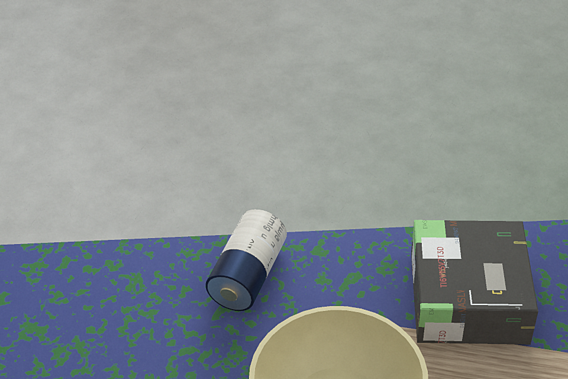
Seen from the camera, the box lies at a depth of 64cm.
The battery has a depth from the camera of 66cm.
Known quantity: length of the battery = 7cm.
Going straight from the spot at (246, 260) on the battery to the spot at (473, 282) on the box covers 14cm.
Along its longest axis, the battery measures 7cm.
